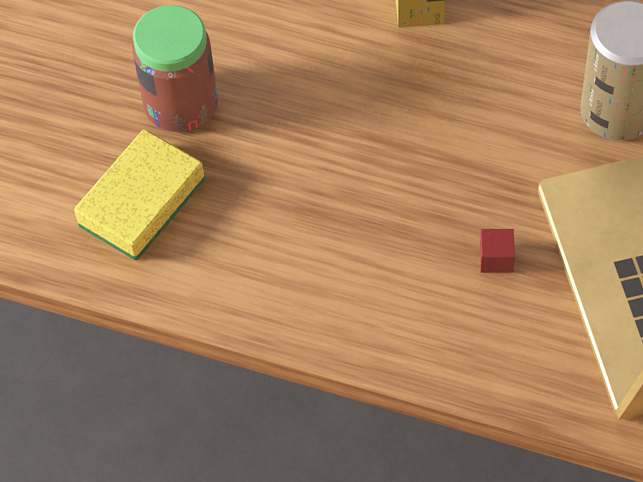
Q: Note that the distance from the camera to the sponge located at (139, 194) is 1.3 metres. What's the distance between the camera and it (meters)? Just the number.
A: 1.3
